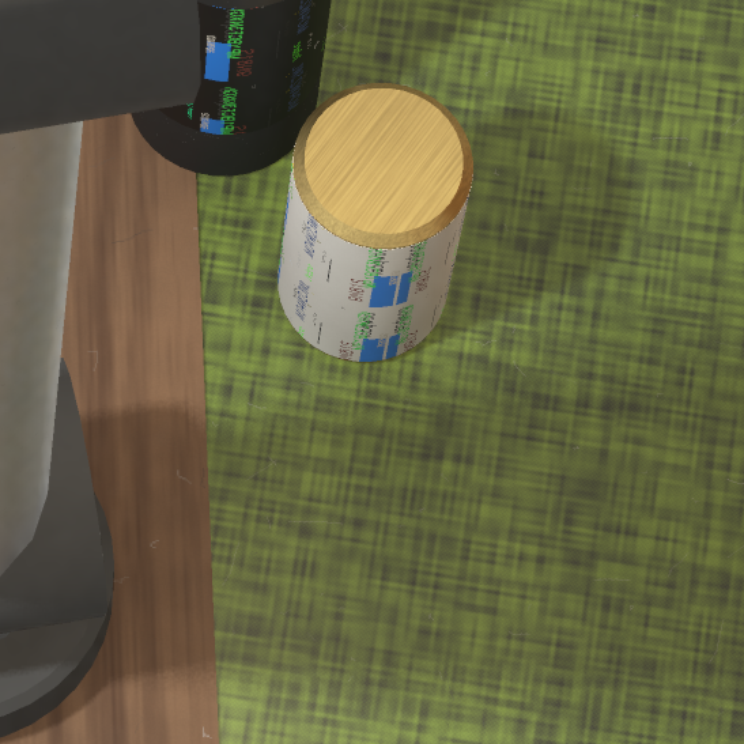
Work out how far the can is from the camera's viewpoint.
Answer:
about 1.61 m
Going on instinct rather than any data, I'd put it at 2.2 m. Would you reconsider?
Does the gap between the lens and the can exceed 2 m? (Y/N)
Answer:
N
